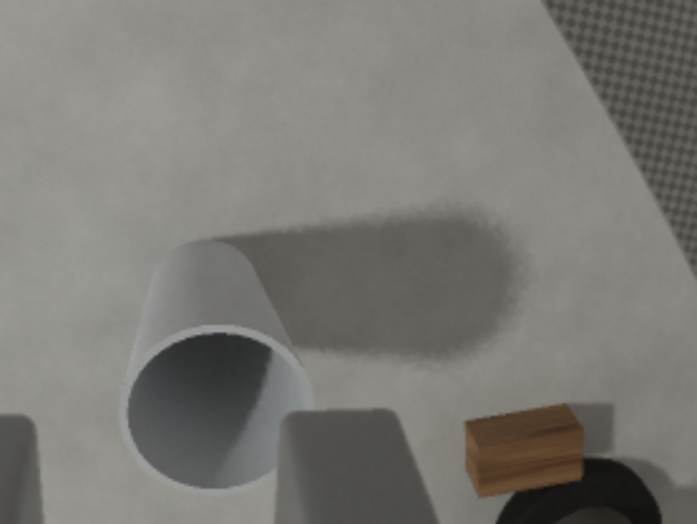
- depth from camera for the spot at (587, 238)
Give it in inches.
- about 19.1 in
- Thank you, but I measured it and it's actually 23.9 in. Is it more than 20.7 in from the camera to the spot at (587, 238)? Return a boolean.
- true
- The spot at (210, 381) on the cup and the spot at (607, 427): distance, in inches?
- about 10.4 in
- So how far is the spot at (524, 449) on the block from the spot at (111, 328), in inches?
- about 9.7 in
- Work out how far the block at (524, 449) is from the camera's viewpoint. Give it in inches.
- about 24.2 in
